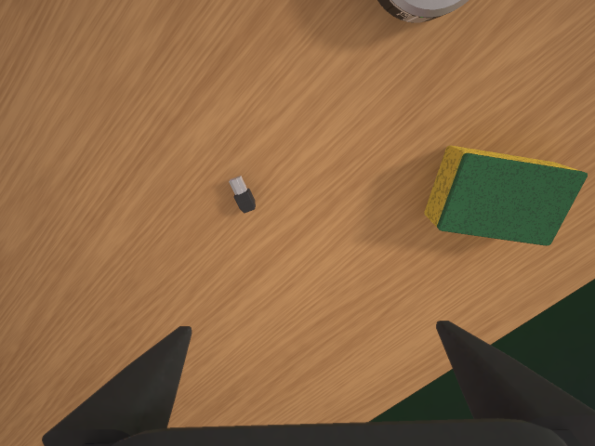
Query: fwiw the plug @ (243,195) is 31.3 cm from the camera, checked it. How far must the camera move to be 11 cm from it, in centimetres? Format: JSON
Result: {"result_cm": 20.3}
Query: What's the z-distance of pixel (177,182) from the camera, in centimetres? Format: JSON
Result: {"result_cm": 32}
